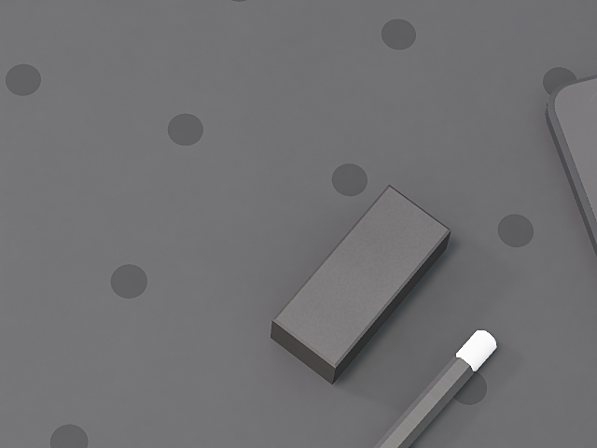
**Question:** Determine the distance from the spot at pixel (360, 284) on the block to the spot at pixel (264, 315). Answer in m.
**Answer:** 0.033 metres

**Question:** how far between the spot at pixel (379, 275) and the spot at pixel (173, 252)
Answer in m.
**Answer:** 0.066 metres

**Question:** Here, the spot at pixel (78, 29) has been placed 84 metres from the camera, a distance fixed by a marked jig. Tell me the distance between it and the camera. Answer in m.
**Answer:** About 0.747 metres, going by the photo. Is 84 metres a typo?

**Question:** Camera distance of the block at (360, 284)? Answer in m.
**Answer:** 0.699 metres

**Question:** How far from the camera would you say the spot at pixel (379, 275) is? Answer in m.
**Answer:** 0.7 metres

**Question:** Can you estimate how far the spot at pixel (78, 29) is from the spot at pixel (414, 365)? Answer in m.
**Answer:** 0.156 metres

